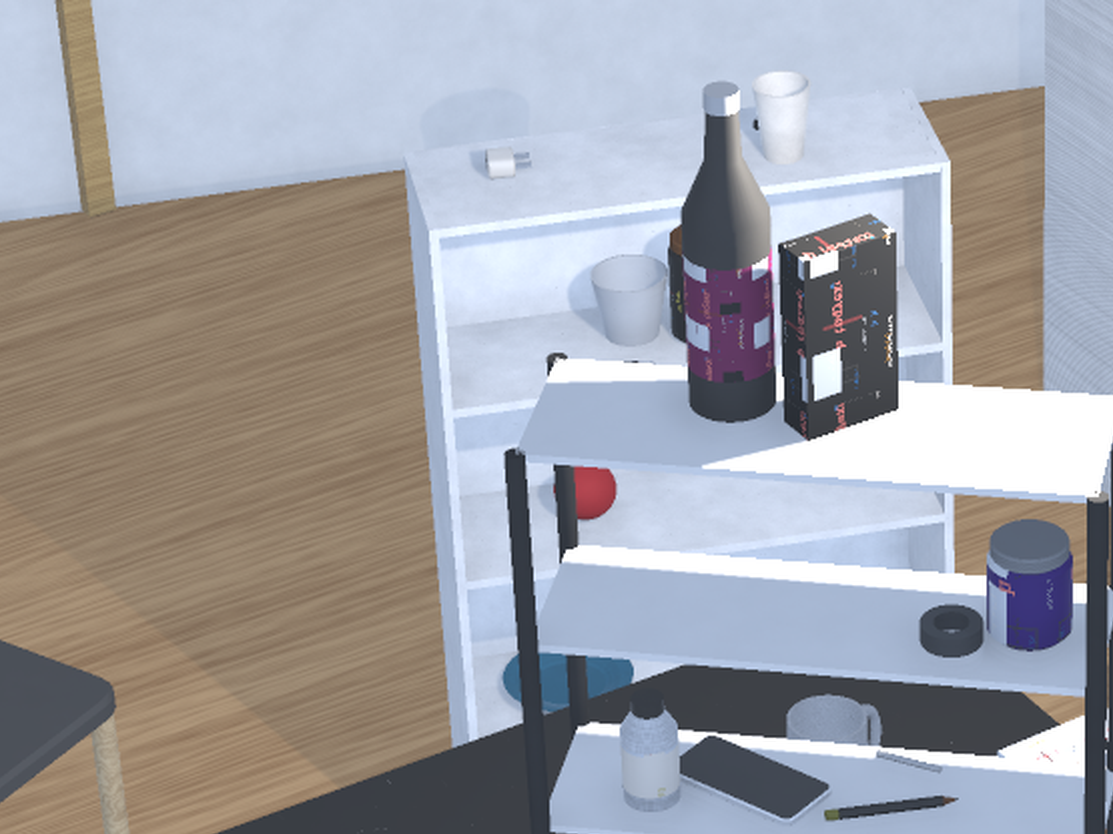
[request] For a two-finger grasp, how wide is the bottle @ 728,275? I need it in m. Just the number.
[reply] 0.07
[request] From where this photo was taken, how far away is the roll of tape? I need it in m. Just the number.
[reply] 4.03
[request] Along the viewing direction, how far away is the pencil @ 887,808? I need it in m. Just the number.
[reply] 4.18
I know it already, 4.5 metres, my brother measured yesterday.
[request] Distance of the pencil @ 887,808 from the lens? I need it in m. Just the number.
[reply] 4.5
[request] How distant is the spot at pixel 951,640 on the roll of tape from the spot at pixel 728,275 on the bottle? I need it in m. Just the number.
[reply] 0.41
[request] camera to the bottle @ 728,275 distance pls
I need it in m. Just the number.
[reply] 4.23
